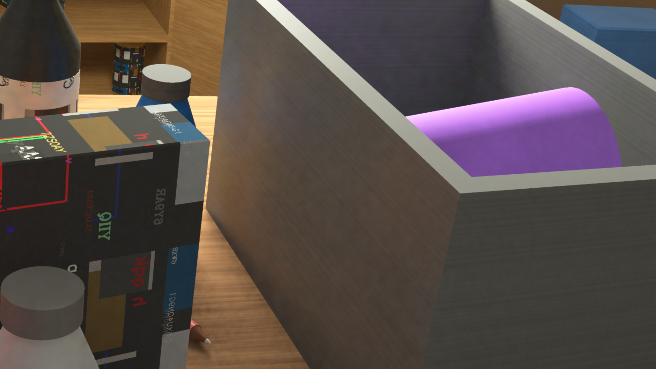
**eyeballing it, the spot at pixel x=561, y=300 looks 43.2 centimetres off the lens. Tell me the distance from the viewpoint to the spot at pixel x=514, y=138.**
57.2 centimetres.

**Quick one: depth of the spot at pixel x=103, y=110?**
47.1 centimetres.

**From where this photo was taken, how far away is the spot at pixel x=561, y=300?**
53.4 centimetres.

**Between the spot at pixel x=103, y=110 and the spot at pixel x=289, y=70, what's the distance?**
18.5 centimetres.

